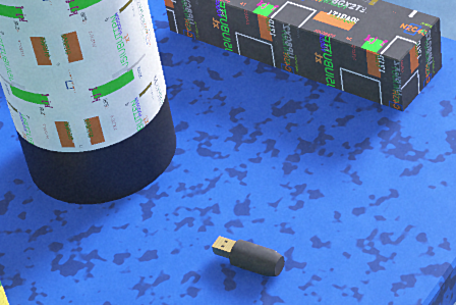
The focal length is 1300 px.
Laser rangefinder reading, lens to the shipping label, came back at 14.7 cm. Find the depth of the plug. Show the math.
Actual size ≈ 1.4 cm
Endpoints: (243, 269), (252, 242)
Apparent size = √((252 - 243)² + (269 - 242)²) = 28 px
Depth = focal length · actual size / apparent size = 1300 · 1.4 / 28 = 65.0 cm
